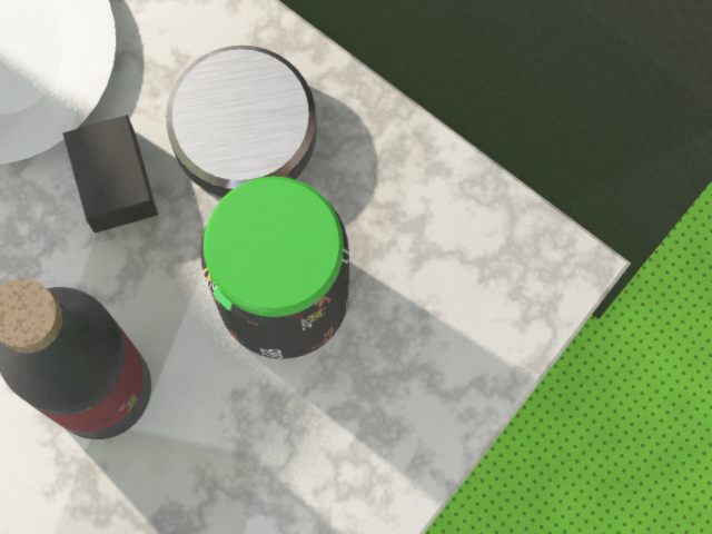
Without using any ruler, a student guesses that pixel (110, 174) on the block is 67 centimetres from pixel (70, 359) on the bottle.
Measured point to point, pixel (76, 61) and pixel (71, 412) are 25 centimetres apart.
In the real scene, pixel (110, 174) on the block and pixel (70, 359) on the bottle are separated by 19 centimetres, point to point.
